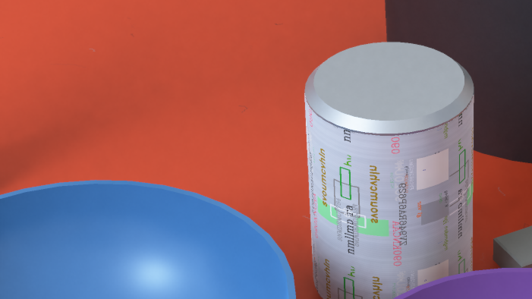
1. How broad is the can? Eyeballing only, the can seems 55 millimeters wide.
72 millimeters.
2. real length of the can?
114 millimeters.
